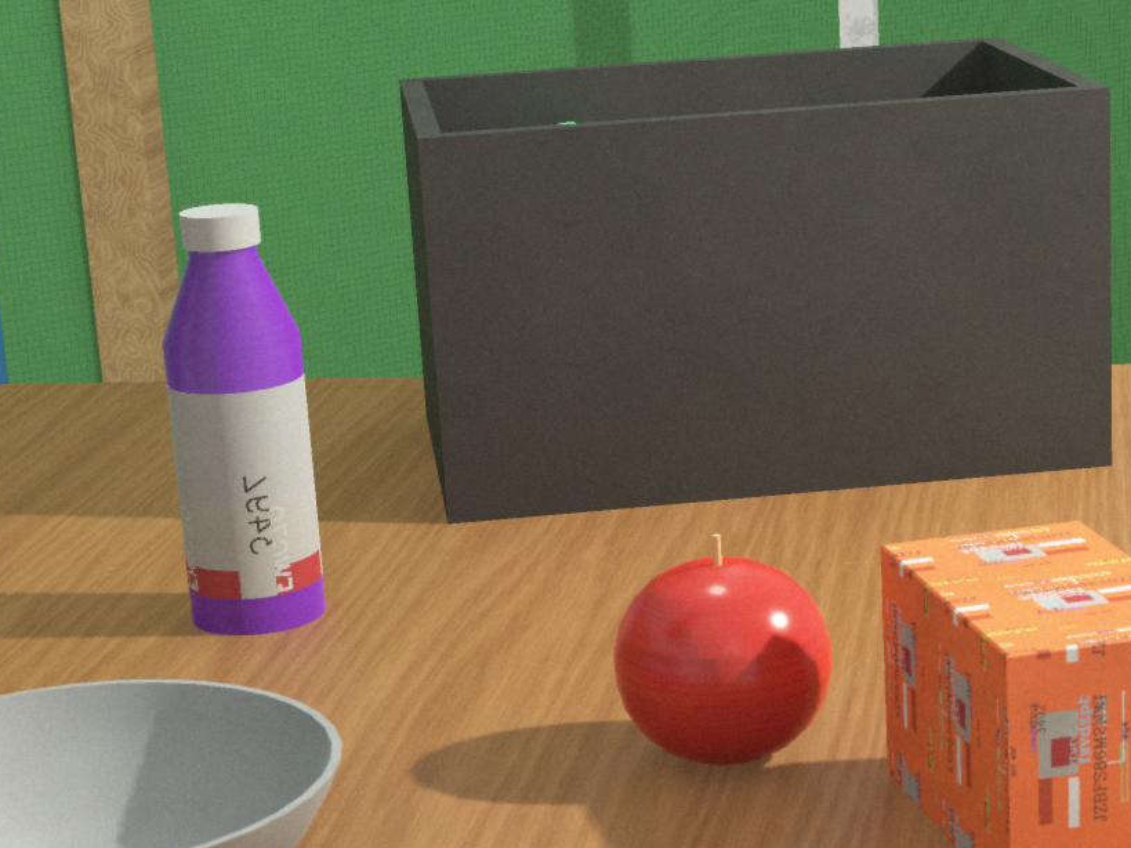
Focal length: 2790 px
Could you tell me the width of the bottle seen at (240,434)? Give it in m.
About 0.052 m
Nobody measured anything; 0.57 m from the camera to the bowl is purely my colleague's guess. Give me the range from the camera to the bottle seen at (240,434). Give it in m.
About 1.072 m
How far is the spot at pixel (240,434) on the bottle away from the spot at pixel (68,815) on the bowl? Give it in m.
About 0.222 m
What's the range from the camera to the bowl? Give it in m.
About 0.894 m
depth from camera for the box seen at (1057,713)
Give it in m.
About 0.798 m
